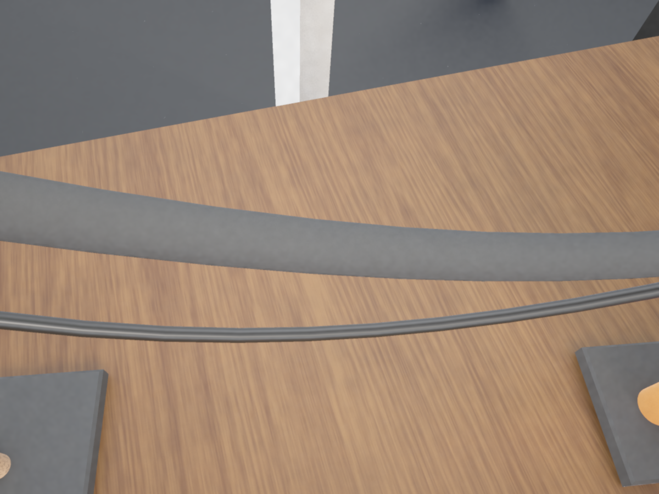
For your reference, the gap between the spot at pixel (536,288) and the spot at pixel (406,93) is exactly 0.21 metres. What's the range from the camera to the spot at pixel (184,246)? 0.092 metres
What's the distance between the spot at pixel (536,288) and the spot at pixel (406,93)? 0.21 metres
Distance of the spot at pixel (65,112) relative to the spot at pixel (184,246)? 1.445 metres
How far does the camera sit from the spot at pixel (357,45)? 1.528 metres
